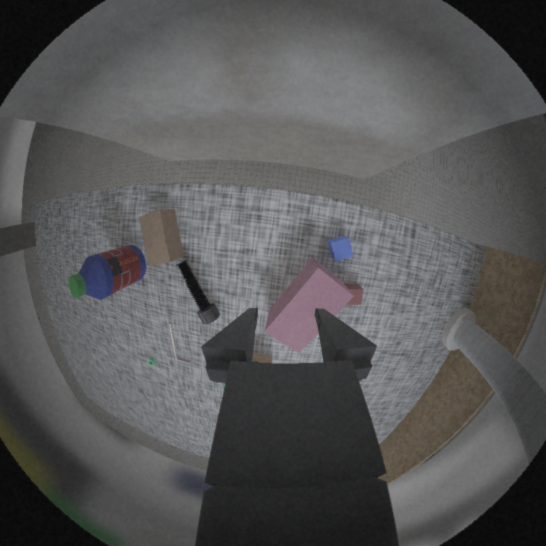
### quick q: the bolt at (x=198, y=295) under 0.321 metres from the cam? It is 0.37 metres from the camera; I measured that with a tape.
no

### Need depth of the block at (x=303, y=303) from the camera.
about 0.299 metres

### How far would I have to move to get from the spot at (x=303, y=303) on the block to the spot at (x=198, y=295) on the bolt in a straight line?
about 0.205 metres

